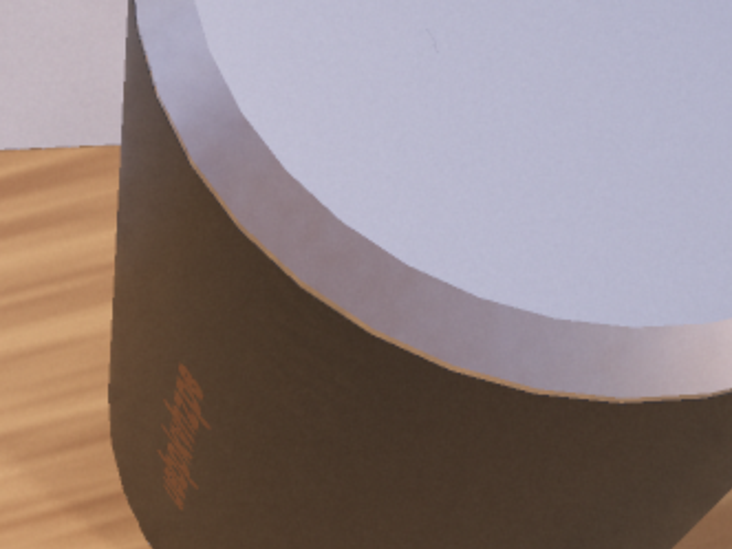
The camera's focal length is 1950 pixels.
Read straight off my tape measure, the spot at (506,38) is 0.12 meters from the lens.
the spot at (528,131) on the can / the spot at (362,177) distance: 0.011 meters
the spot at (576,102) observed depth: 0.119 meters
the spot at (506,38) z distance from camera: 0.12 meters
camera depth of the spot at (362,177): 0.115 meters
